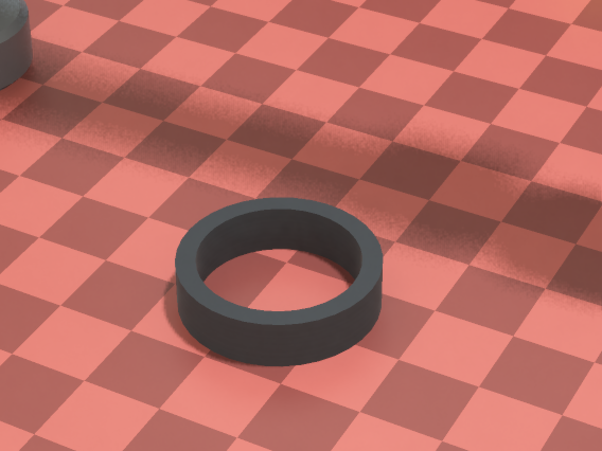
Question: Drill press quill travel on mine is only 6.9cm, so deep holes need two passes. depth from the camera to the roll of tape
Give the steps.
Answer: Physical size ≈ 9.2 cm
Opposite edges: (176, 281), (382, 281)
Size in pixels = 382 - 176 = 206 px
Focal length ≈ 1800 px
Depth = focal length · physical size / size in pixels = 1800 · 9.2 / 206 = 80.4 cm
